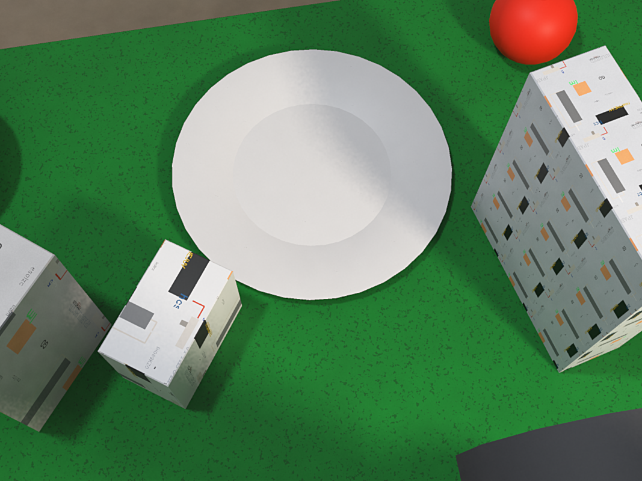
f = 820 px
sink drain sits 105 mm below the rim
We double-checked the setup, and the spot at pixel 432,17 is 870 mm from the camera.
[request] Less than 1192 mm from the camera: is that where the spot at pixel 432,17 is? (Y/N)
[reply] Y
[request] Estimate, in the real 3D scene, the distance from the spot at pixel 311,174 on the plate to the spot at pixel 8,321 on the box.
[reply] 334 mm
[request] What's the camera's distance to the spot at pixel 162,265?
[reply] 660 mm
